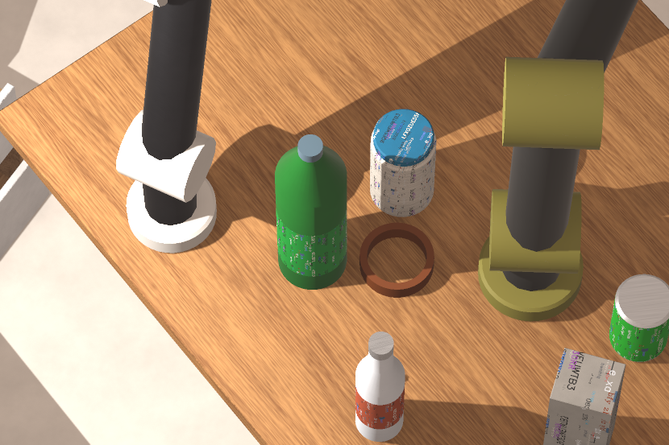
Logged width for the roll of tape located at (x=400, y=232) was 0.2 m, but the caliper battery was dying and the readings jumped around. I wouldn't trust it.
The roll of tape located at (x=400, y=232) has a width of 0.1 m.
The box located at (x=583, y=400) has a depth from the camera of 3.9 m.
